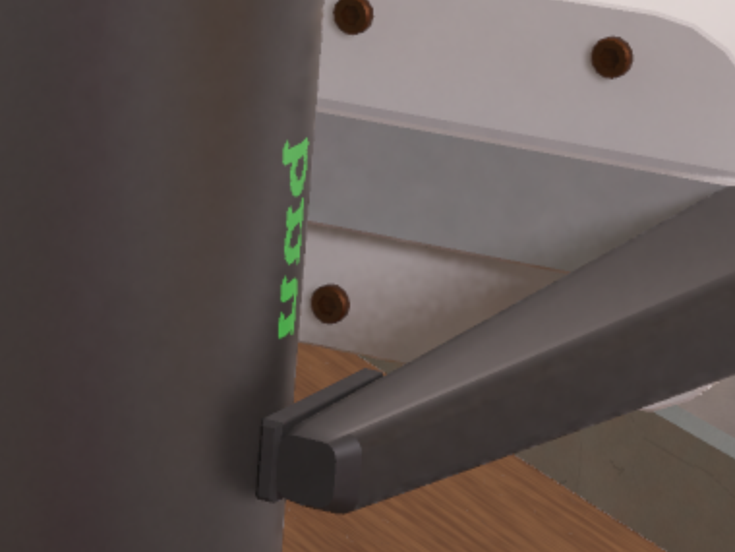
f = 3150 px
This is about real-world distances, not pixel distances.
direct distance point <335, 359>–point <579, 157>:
201.3 cm
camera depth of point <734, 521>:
49.7 cm
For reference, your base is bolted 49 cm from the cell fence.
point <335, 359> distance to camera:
237.9 cm
